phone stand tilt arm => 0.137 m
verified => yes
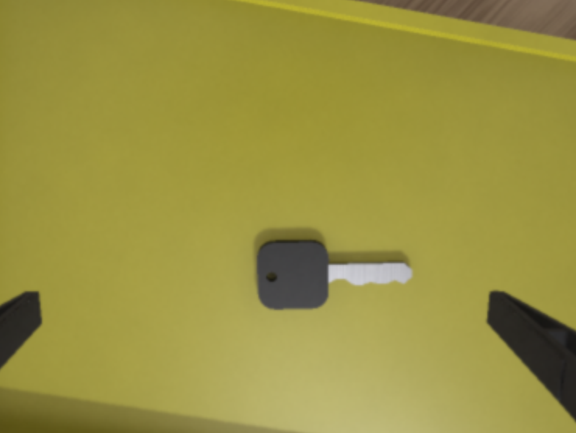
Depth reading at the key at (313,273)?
0.208 m
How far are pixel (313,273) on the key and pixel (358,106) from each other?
0.063 m
